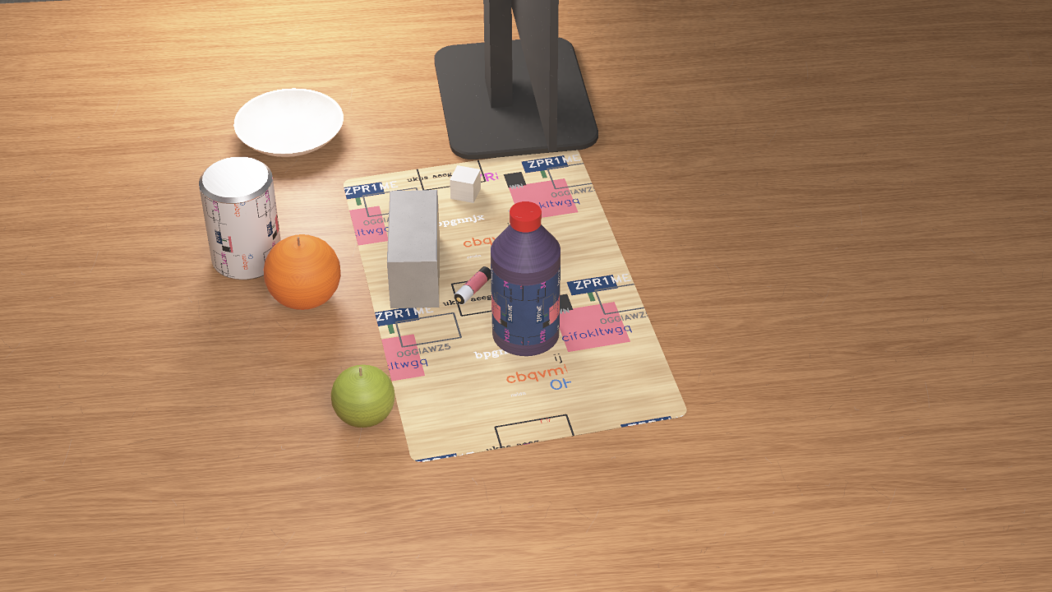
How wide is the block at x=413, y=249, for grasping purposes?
Approx. 0.05 m.
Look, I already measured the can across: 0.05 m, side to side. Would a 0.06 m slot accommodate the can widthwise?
Yes.
